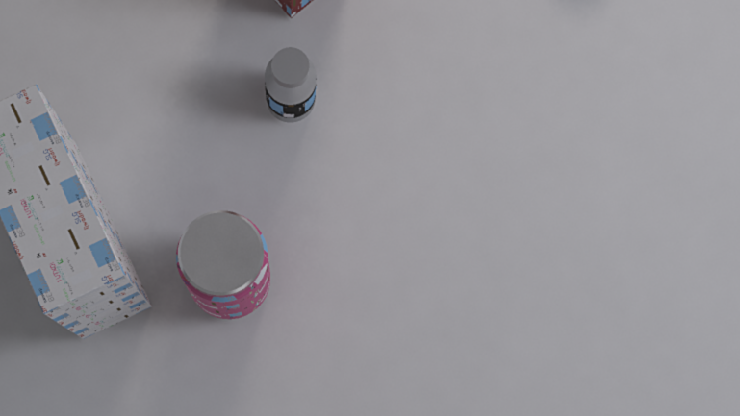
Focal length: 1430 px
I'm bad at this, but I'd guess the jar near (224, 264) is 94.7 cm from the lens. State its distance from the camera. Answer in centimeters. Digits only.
104.9

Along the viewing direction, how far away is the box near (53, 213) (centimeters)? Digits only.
100.2

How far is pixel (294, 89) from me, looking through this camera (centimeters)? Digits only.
114.2

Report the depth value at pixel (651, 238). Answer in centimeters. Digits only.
122.1

